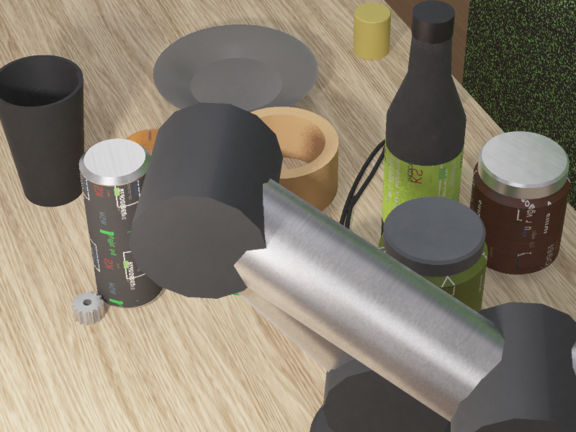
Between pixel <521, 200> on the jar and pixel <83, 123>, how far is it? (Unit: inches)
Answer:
roughly 14.5 inches
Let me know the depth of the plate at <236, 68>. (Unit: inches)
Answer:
roughly 50.9 inches
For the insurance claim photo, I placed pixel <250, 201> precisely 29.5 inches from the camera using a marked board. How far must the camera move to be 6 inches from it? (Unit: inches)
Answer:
23.5 inches
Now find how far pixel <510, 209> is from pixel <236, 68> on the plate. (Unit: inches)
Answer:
roughly 14.6 inches
